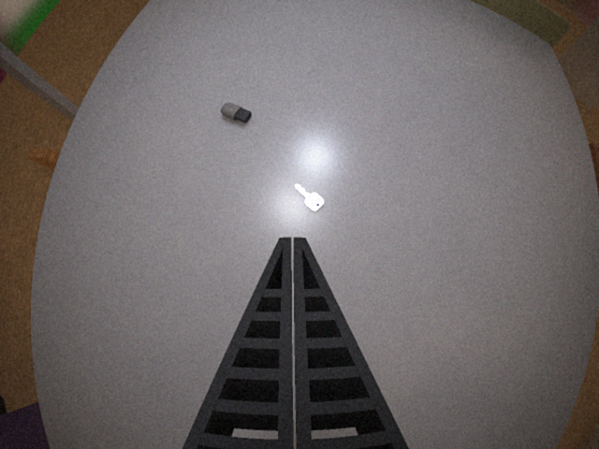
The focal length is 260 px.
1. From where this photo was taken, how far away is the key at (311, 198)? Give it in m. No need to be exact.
0.3 metres
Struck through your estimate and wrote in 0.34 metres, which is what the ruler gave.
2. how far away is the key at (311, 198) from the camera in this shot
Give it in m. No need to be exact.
0.34 metres
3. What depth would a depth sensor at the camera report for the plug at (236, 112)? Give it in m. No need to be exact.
0.35 metres
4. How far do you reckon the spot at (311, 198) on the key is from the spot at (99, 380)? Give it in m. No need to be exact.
0.47 metres
